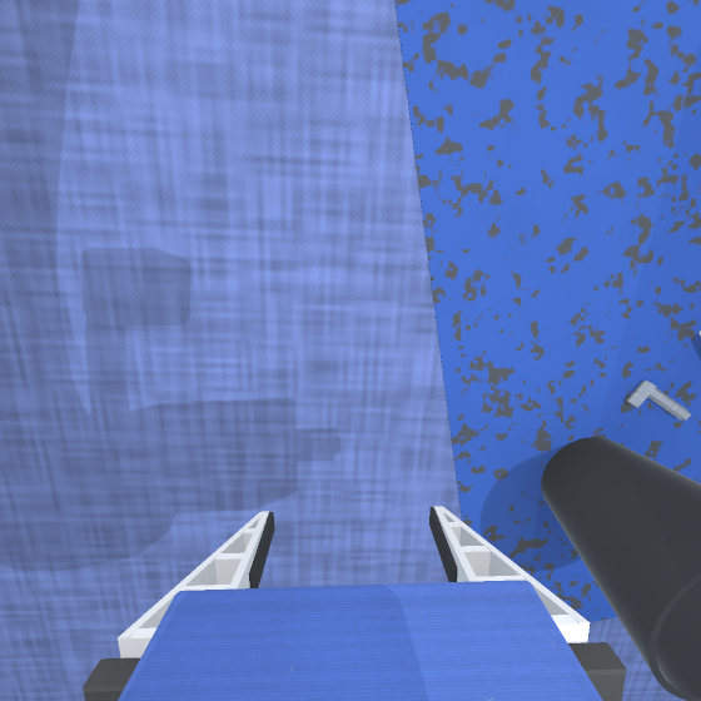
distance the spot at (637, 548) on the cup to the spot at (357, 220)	19 centimeters.
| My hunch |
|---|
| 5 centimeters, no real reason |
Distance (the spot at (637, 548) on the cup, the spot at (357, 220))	19 centimeters.
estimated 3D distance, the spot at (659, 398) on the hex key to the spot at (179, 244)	28 centimeters.
